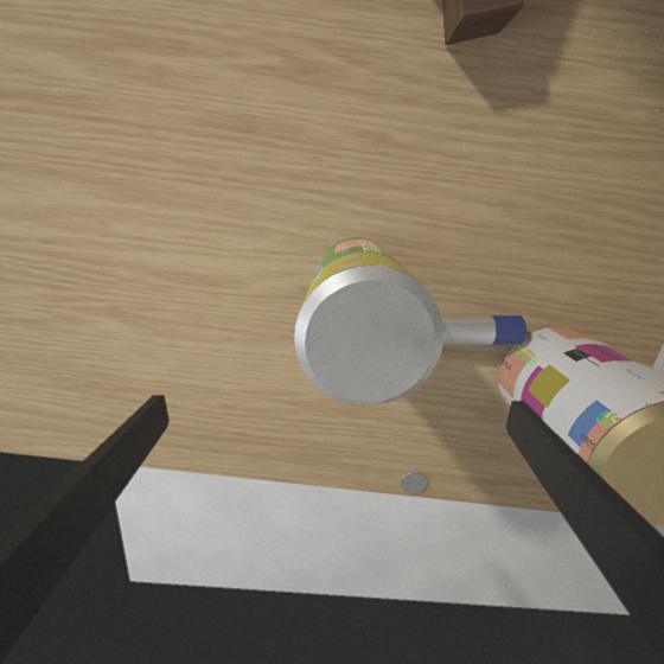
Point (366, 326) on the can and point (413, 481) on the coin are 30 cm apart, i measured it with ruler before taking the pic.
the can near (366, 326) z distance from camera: 15.3 cm
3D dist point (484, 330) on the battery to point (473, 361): 4.9 cm
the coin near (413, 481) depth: 39 cm
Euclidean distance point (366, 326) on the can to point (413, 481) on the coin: 30 cm
